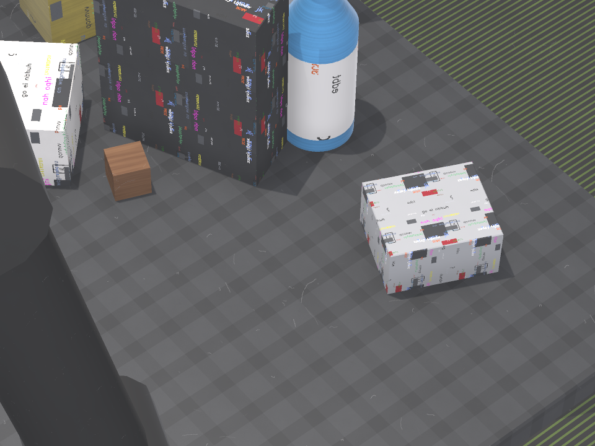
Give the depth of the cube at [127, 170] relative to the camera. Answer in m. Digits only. 1.77
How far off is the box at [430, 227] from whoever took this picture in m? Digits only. 1.71
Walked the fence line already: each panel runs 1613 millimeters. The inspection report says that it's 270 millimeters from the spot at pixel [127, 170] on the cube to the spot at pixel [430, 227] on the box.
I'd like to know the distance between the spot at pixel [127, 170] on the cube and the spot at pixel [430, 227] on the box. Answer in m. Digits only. 0.27
